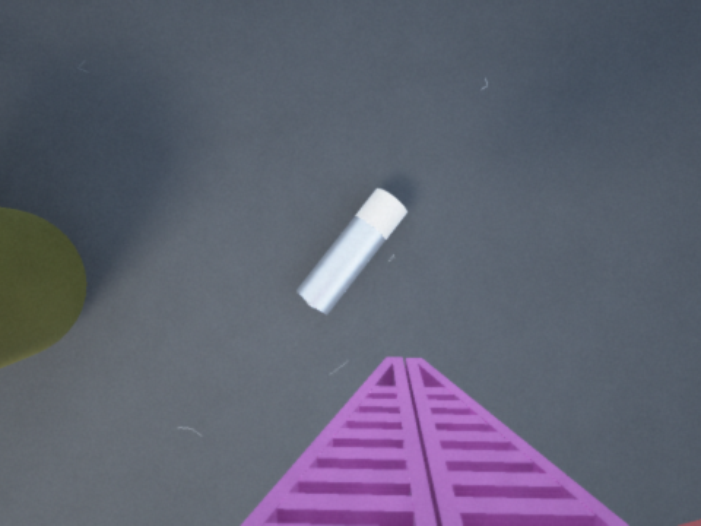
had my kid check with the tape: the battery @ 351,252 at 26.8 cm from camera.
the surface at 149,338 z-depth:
27.8 cm
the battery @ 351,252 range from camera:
26.8 cm
